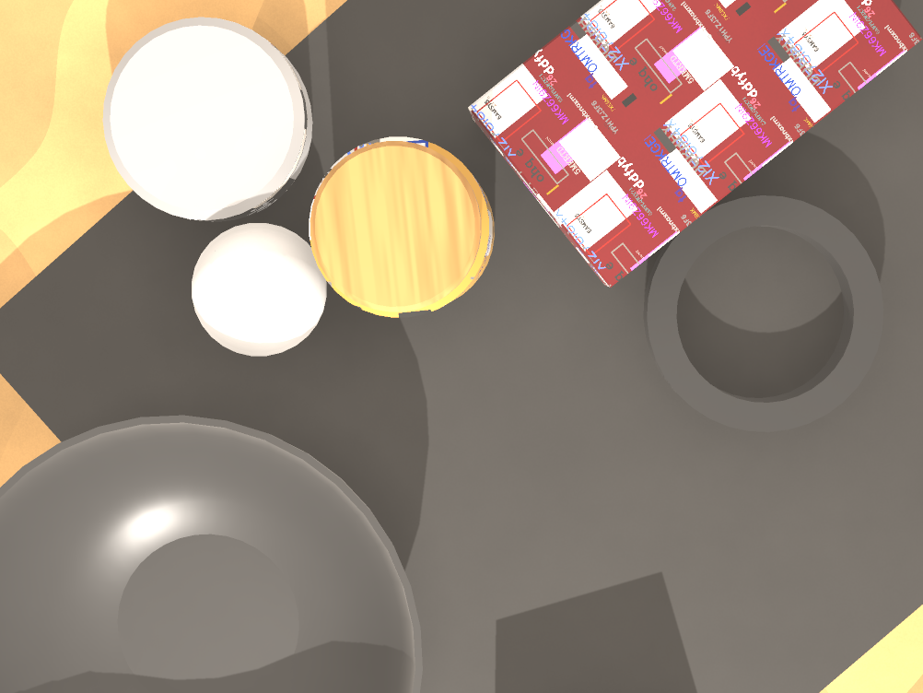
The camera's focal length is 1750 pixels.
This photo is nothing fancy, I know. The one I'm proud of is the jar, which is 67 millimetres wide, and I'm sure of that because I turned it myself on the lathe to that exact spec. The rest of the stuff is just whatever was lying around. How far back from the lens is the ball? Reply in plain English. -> That's 698 millimetres.
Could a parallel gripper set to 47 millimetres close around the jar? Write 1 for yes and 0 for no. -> 0
